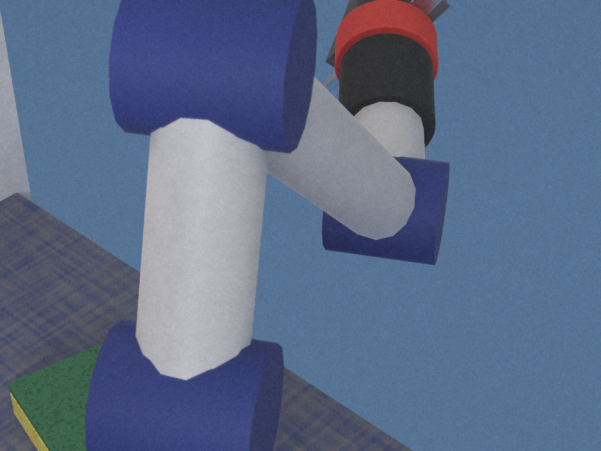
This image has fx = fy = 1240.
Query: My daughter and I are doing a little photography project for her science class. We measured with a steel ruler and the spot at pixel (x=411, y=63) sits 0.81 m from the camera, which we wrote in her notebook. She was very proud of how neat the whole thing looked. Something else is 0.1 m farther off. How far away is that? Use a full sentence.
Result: Going by the figure you gave, it's 0.91 m.
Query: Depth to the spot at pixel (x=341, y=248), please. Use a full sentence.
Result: Along the camera's viewing axis, the spot at pixel (x=341, y=248) is 0.752 m out.
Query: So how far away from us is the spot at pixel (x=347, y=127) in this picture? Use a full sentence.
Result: The z-distance from the camera to the spot at pixel (x=347, y=127) is 0.587 m.
